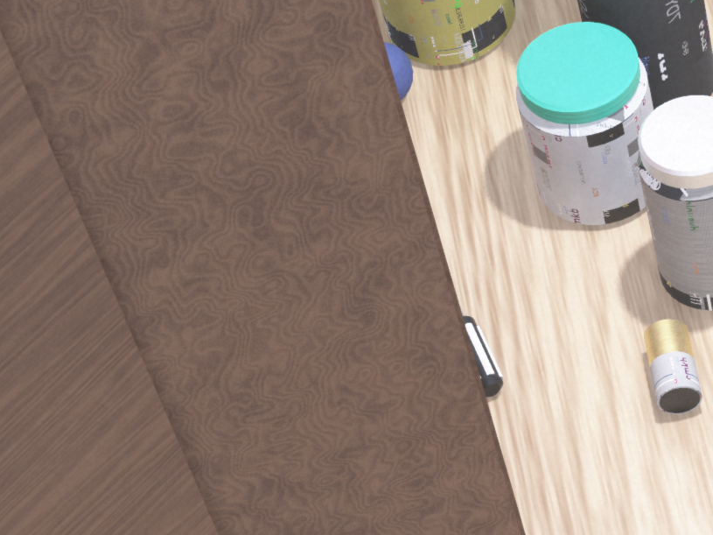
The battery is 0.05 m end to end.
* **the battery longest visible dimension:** 0.05 m
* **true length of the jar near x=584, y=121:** 0.11 m
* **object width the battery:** 0.02 m
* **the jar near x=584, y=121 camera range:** 1.46 m
